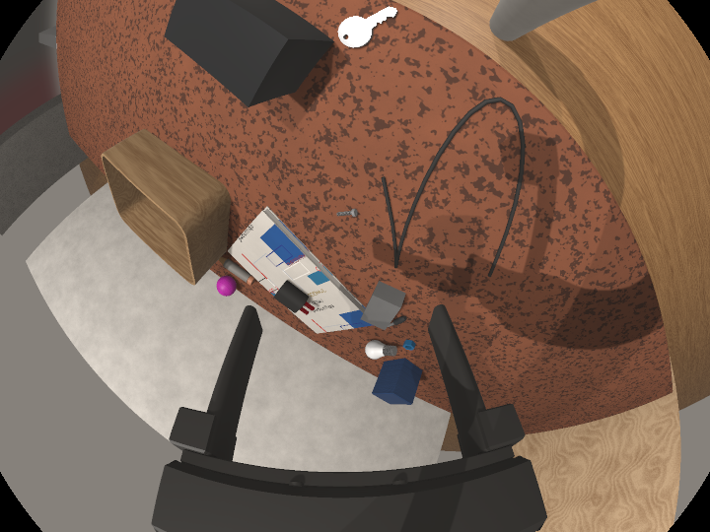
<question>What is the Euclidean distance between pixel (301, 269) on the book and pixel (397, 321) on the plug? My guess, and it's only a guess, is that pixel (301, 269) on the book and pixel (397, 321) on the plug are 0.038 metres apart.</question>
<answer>0.143 metres.</answer>
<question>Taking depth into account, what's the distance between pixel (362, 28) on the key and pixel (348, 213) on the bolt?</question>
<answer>0.162 metres.</answer>
